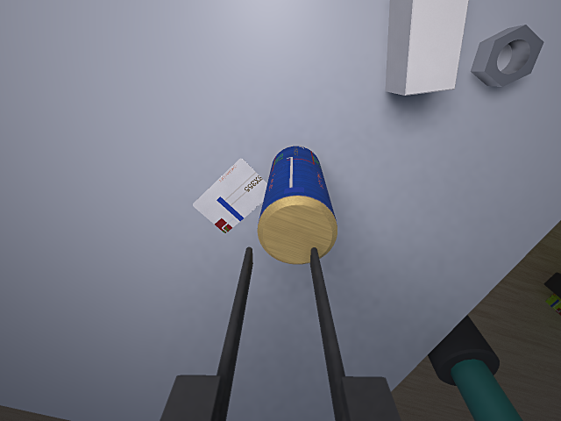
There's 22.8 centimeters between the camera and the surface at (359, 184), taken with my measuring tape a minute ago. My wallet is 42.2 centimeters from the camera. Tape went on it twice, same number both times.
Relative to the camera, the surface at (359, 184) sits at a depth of 22.8 centimeters.
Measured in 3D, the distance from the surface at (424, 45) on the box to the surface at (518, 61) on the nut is 8.2 centimeters.
